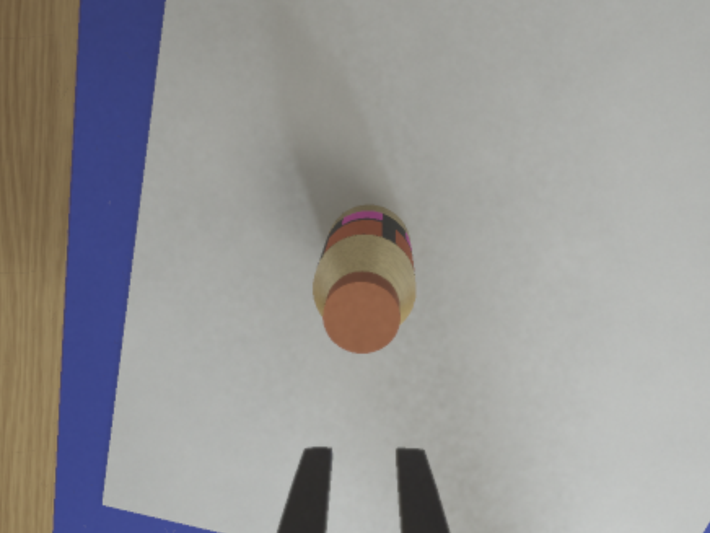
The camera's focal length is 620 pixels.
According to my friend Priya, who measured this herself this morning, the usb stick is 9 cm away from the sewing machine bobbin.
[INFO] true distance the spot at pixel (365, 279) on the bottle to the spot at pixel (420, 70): 12 cm
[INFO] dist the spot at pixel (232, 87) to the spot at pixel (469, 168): 12 cm
